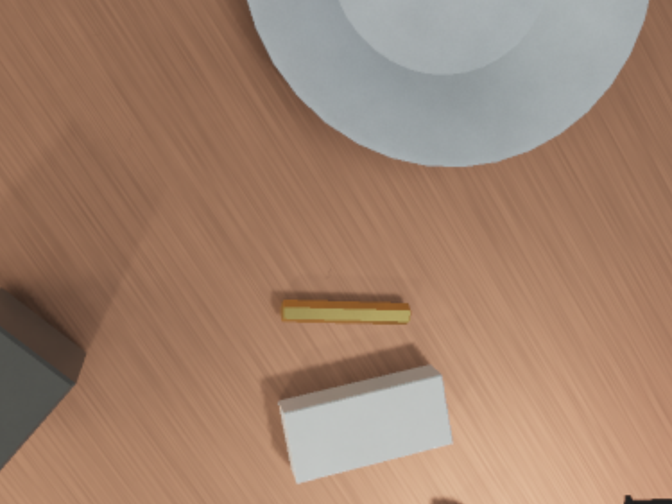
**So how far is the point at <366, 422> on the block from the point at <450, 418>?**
Straight line: 40 mm.

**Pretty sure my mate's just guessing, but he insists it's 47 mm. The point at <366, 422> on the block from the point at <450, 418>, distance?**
Somewhere around 40 mm.

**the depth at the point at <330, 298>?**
The depth is 303 mm.

